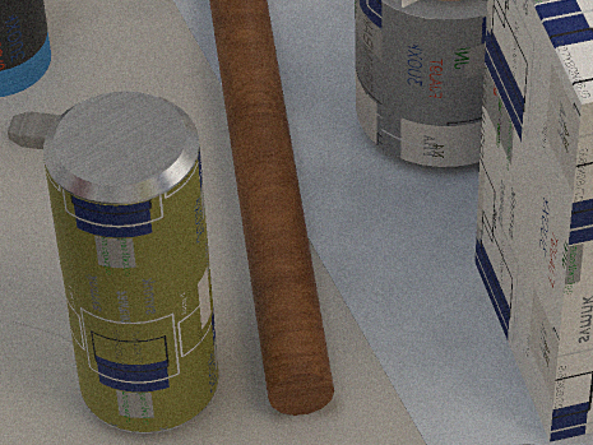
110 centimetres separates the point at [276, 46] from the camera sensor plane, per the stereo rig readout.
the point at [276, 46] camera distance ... 110 centimetres
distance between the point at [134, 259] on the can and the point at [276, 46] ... 26.5 centimetres
